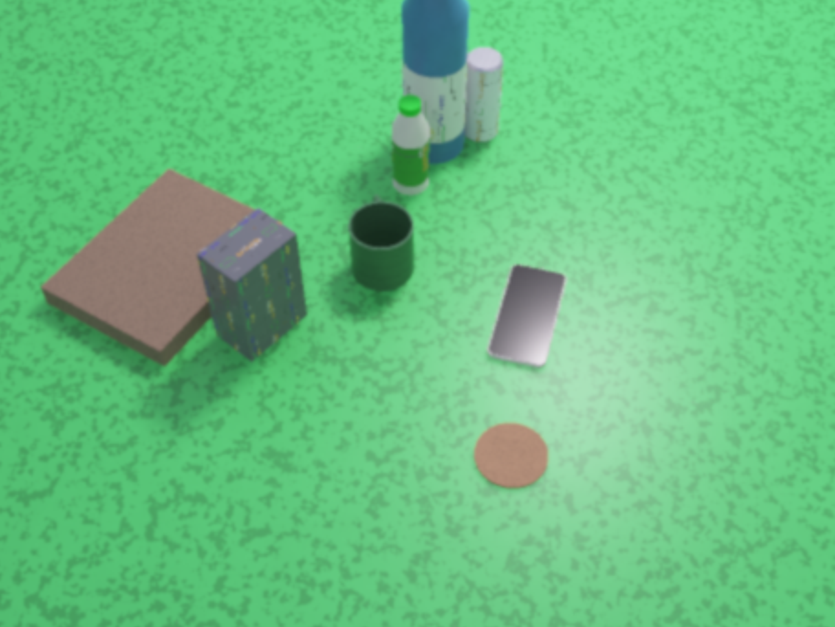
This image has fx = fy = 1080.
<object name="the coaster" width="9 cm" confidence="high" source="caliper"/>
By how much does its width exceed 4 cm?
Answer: 5 cm
